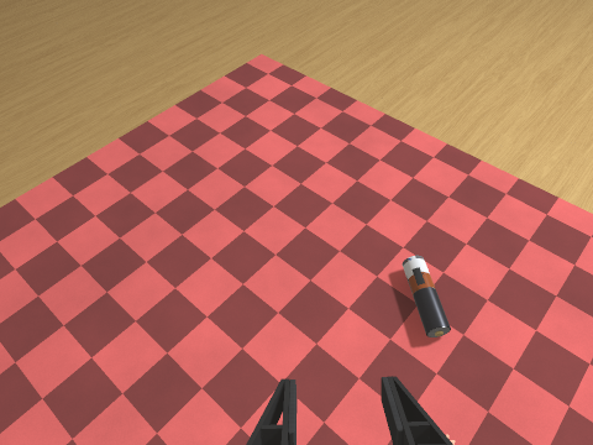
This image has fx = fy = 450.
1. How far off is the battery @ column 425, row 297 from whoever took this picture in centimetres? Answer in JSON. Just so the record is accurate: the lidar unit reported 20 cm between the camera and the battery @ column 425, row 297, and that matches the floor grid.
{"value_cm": 20}
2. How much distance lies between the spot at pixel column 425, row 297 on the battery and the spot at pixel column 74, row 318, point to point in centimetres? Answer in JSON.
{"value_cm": 16.2}
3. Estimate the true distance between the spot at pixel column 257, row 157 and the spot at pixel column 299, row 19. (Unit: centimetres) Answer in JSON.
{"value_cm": 121}
